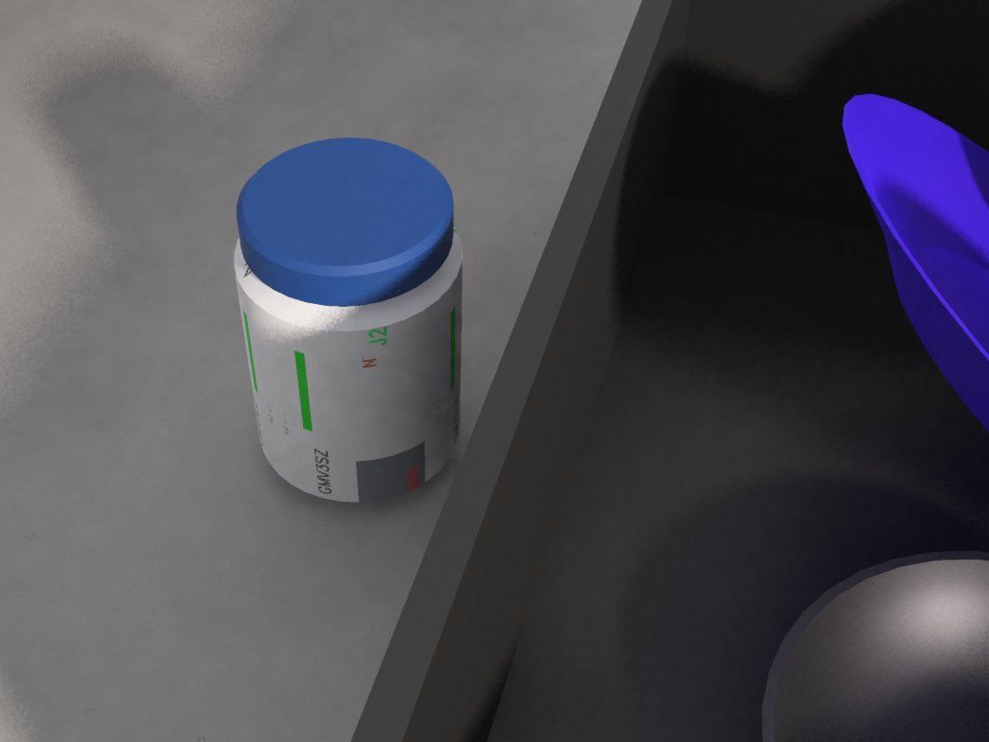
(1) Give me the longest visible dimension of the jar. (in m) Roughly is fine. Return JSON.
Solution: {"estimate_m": 0.11}
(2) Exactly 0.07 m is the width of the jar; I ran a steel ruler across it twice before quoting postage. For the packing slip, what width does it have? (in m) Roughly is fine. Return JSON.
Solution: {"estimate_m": 0.07}
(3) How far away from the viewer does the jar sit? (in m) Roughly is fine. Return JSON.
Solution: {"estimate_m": 0.41}
